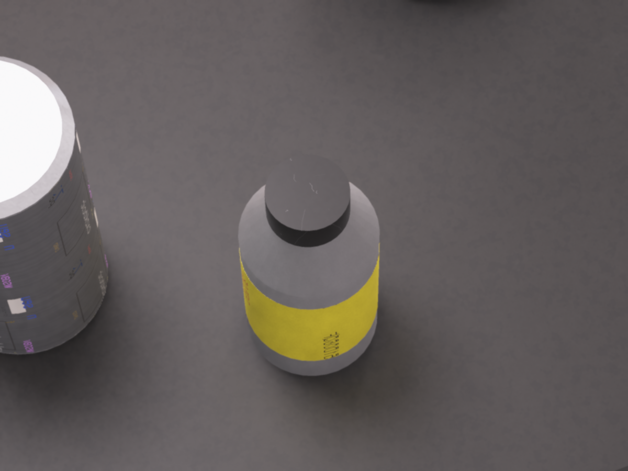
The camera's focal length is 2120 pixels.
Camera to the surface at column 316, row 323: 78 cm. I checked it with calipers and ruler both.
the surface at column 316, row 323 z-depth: 78 cm.
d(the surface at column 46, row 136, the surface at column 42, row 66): 16.1 cm.
